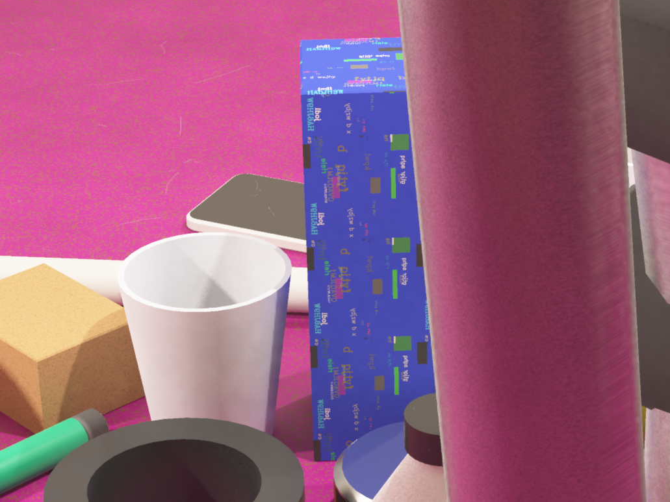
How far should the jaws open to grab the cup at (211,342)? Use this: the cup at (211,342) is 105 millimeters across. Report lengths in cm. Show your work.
Real size ~ 10.5 cm, as given
So the width is 10.5 cm.
